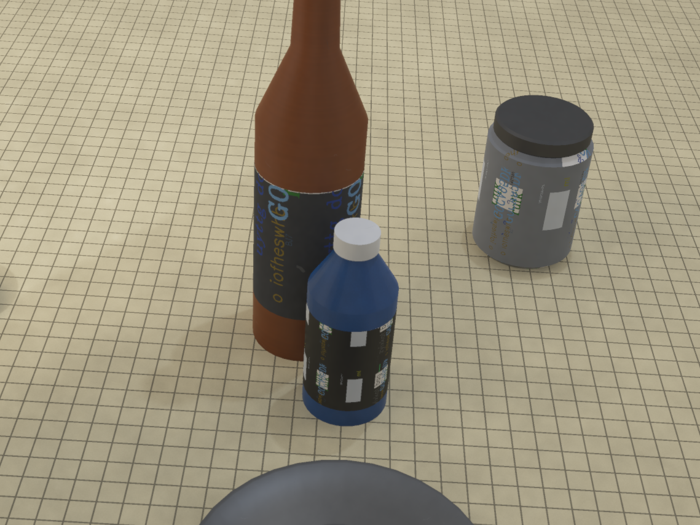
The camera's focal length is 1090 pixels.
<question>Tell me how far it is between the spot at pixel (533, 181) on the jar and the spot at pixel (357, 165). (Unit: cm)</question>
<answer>about 19.2 cm</answer>
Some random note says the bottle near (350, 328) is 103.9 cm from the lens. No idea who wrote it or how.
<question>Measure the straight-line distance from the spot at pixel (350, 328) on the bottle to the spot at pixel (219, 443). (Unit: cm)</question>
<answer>about 12.4 cm</answer>
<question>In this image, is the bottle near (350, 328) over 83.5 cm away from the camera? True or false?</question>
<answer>false</answer>
